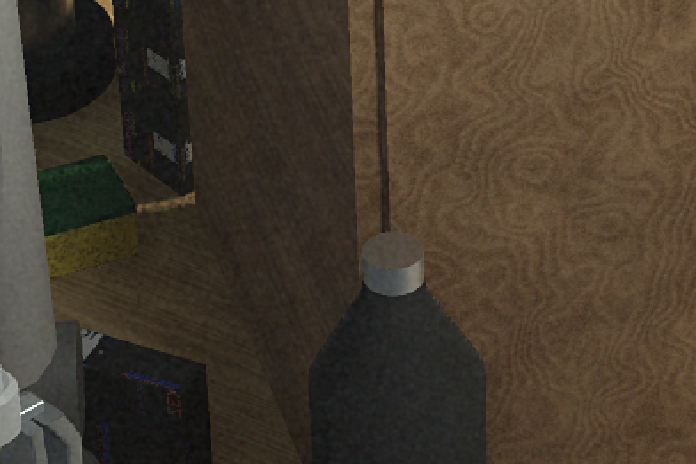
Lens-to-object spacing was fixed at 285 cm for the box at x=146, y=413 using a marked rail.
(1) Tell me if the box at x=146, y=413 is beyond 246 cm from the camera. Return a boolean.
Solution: true
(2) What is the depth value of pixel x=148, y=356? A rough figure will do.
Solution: 286 cm
